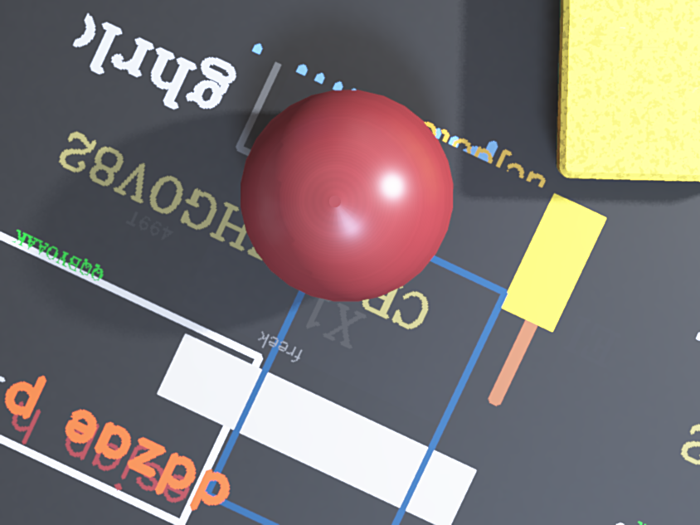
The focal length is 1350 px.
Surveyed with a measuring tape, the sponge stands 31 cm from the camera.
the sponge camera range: 31 cm
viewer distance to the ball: 28 cm
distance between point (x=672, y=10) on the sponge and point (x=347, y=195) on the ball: 9 cm
